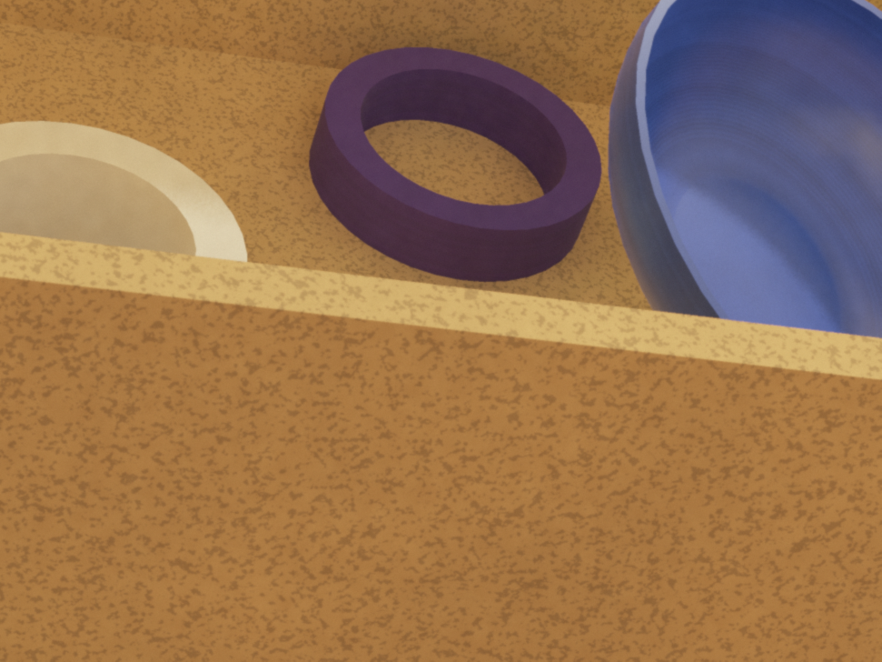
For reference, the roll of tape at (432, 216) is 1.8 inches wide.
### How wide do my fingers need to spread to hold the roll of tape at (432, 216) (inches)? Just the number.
1.8

